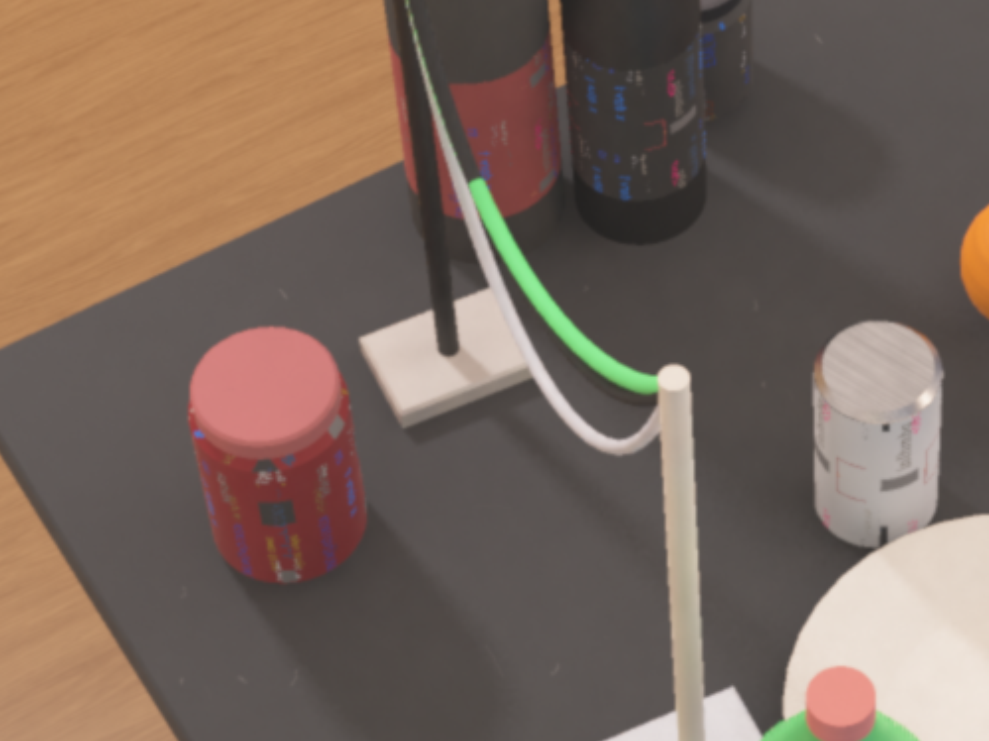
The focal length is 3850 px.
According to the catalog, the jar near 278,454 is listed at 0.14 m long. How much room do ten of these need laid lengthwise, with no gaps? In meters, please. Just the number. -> 1.4
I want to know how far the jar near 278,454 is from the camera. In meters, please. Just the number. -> 1.94
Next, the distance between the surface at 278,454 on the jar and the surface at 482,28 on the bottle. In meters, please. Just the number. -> 0.25
